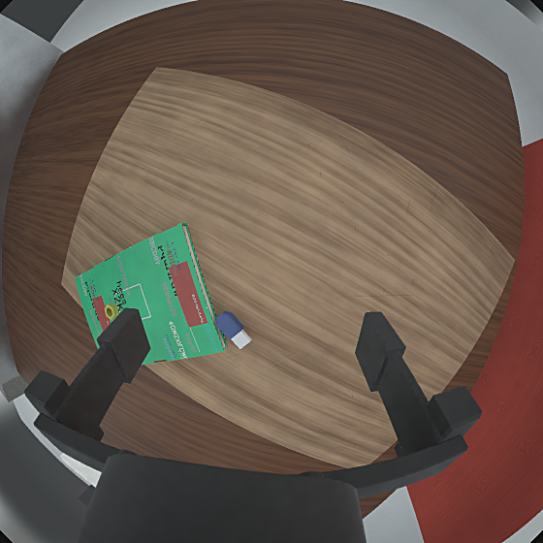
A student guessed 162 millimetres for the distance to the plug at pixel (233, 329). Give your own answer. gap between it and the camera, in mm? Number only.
207
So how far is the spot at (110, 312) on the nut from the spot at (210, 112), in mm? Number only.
249
